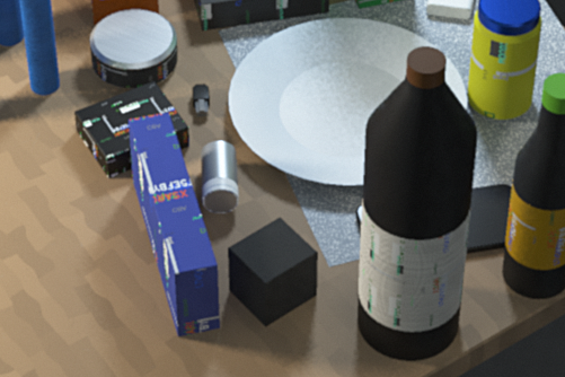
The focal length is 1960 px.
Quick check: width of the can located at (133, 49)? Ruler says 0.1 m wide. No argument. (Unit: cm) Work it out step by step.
Actual size: about 10.0 cm, as given
No estimate is needed, so the answer is 10.0 cm.
